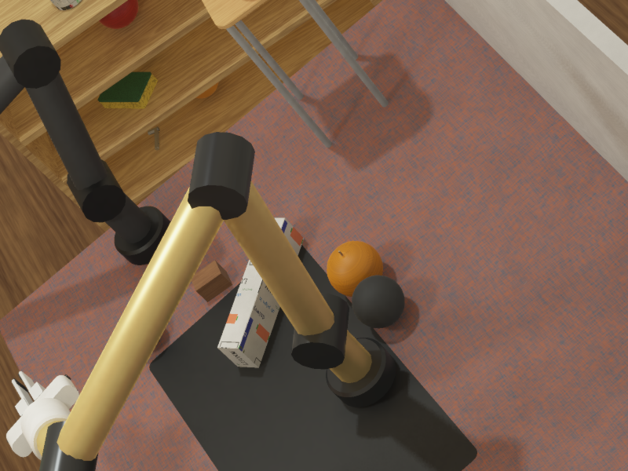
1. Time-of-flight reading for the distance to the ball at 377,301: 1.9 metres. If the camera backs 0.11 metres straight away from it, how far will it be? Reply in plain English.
That would be 2.01 metres.
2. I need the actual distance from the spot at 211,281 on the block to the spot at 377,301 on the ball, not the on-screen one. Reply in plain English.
The 3D distance between the spot at 211,281 on the block and the spot at 377,301 on the ball comes to 0.26 metres.
